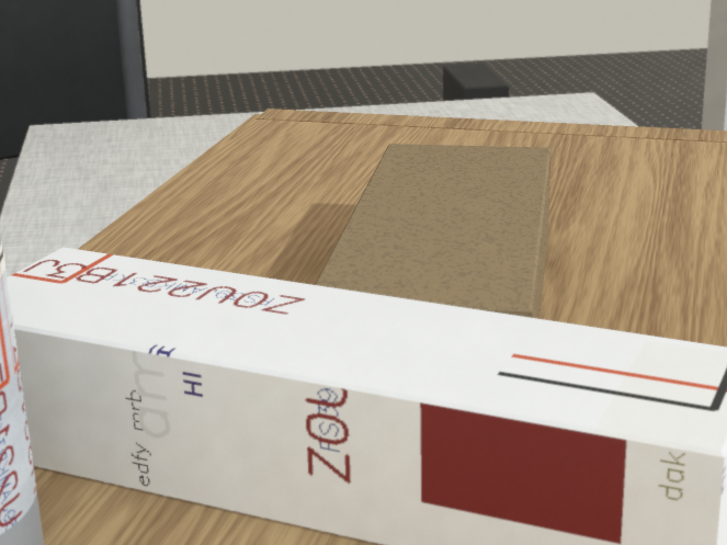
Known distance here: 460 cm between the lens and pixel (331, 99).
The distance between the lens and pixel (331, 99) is 460 cm.
